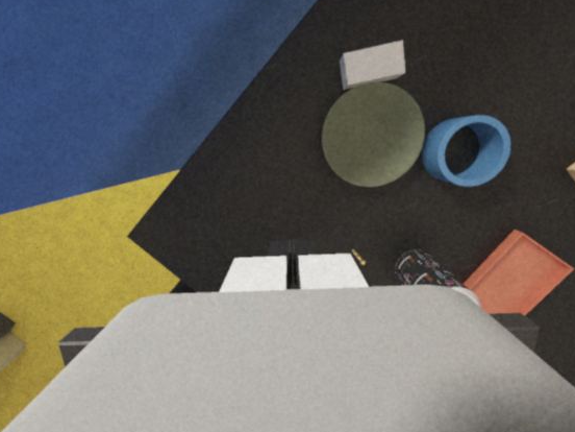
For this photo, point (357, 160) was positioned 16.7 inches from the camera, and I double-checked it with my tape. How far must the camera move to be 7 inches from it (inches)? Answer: 9.7 inches.
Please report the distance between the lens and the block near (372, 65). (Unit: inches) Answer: 13.9 inches.
